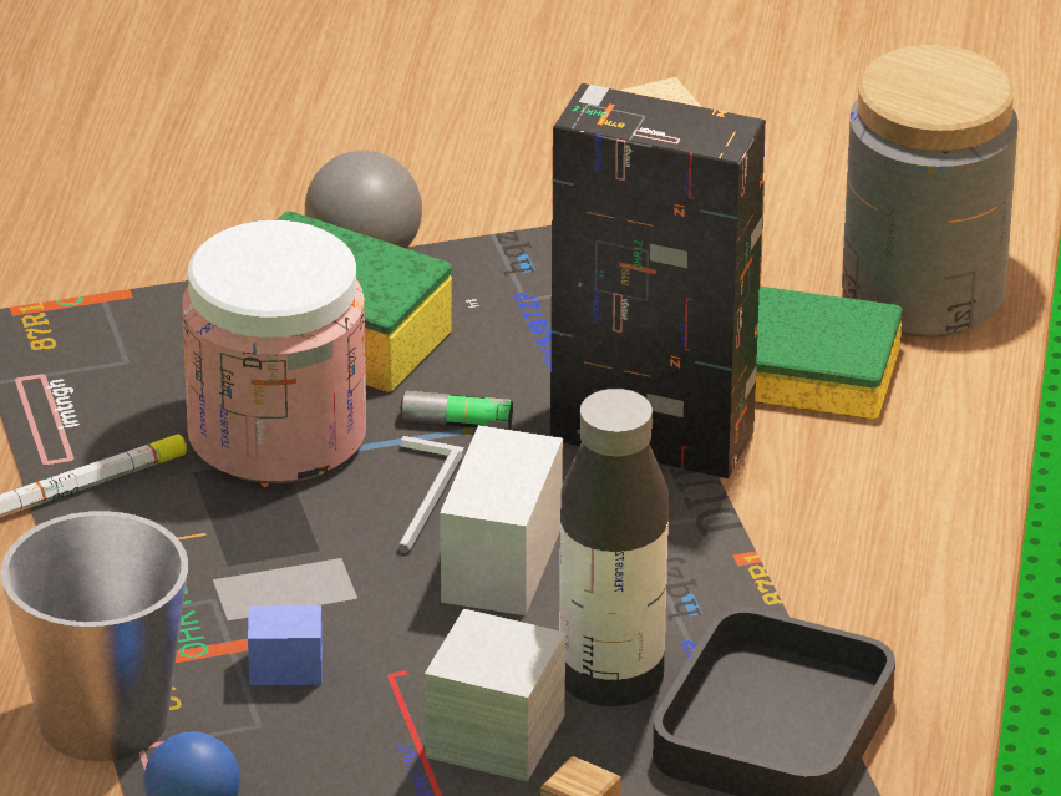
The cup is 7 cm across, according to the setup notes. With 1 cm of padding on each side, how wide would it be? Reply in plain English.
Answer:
That would be 9 cm.
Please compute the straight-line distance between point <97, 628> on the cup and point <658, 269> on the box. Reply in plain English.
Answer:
I get 33 cm.
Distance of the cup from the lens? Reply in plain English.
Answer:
210 cm.
